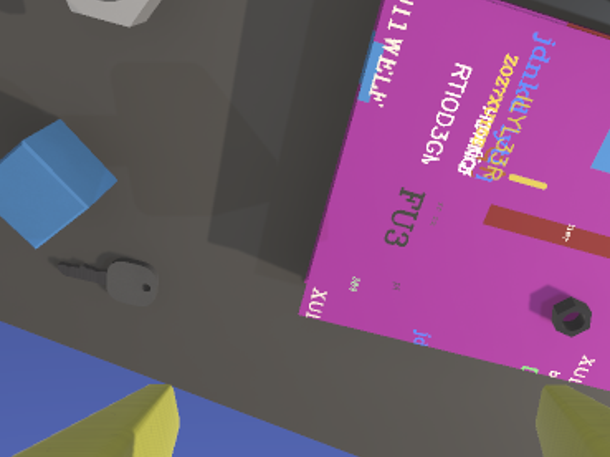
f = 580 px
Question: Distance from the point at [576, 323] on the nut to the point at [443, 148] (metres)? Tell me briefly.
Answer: It's about 0.089 m.

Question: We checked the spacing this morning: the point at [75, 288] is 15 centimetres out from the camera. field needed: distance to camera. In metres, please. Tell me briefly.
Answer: According to the information above, 0.15 m.

